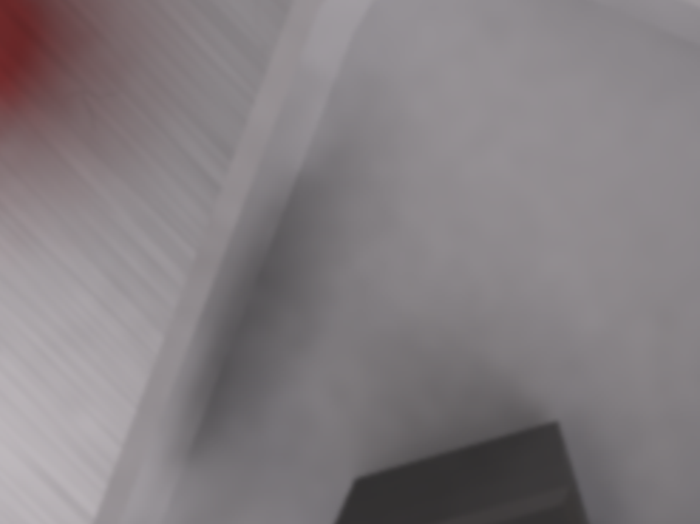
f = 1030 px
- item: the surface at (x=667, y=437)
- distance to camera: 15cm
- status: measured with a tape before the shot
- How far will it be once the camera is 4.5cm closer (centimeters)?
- 10.5cm
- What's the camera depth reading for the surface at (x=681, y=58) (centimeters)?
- 14.3cm
